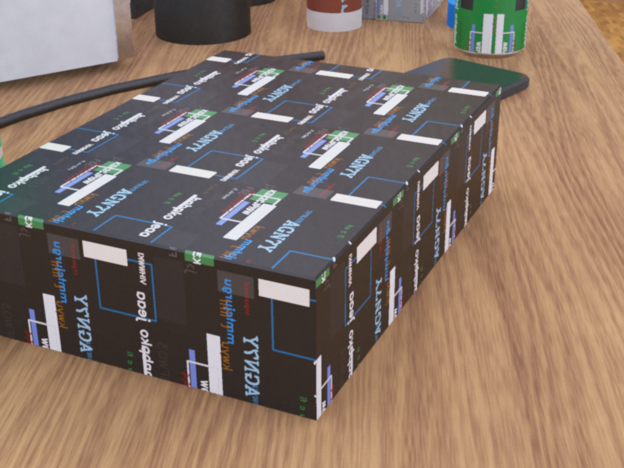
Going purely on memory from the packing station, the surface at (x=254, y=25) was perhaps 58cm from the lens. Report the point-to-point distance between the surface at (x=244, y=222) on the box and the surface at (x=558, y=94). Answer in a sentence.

The direct distance between the surface at (x=244, y=222) on the box and the surface at (x=558, y=94) works out to 37cm.

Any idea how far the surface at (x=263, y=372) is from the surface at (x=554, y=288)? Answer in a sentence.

From the surface at (x=263, y=372) to the surface at (x=554, y=288) it is 15cm.

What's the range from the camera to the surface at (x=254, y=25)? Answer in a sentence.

Seen from the camera, the surface at (x=254, y=25) lies at a depth of 86cm.

